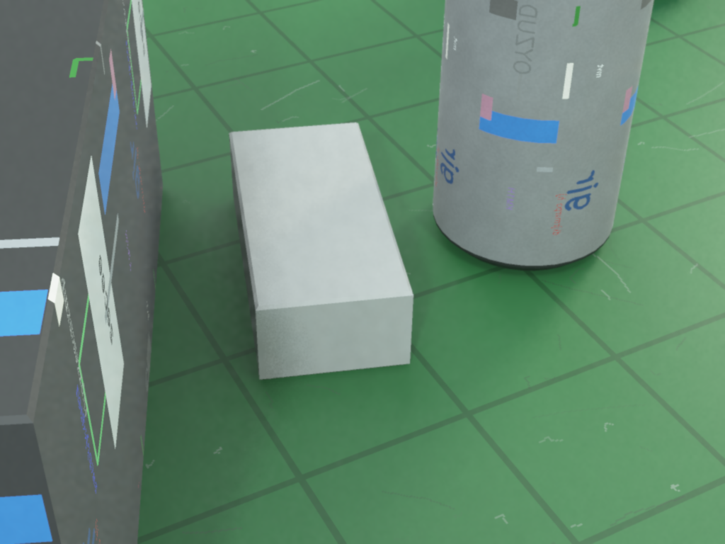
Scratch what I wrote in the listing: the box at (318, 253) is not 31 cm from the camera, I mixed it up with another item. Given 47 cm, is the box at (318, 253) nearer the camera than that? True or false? True
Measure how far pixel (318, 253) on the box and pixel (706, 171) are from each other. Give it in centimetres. About 15 cm
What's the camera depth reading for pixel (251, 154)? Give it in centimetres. About 33 cm
